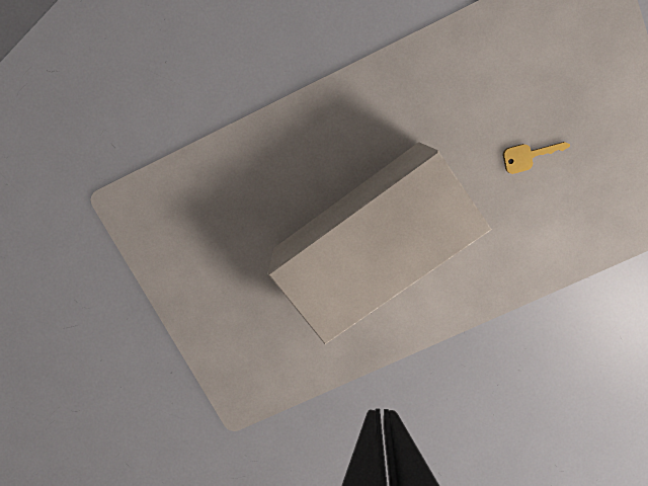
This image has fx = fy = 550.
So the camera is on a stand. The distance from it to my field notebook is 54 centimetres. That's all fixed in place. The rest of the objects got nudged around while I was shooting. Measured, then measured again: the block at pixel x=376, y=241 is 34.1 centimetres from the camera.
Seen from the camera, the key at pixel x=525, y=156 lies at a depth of 38.9 centimetres.
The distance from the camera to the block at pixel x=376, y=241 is 34.1 centimetres.
